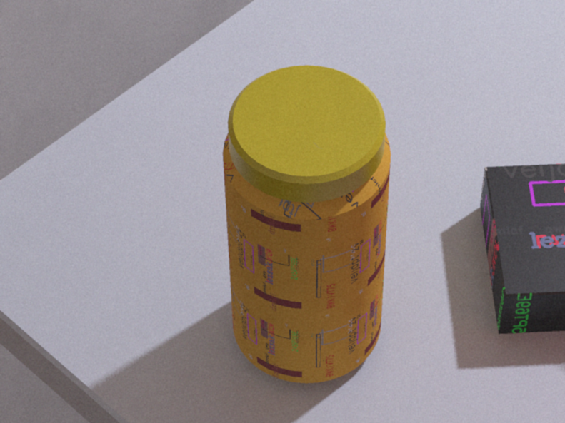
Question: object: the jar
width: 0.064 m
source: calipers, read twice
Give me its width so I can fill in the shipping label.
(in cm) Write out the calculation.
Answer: Real span ≈ 6.4 cm, as given
There's nothing to calculate: the width is 6.4 cm.
